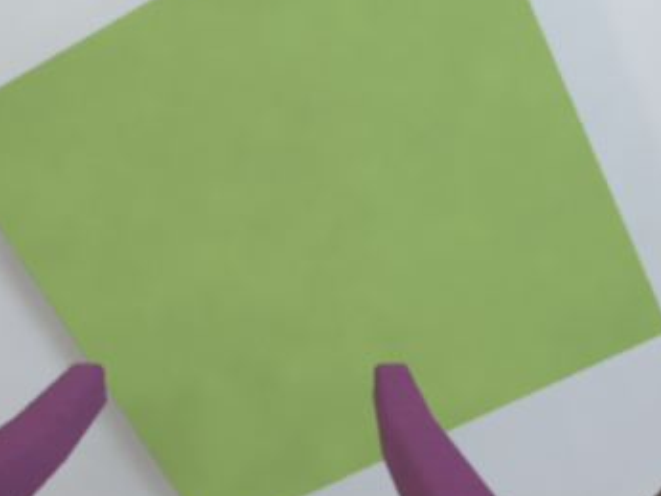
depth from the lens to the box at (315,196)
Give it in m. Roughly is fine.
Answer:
0.26 m
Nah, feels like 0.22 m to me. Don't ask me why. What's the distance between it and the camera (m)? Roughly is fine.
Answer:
0.26 m
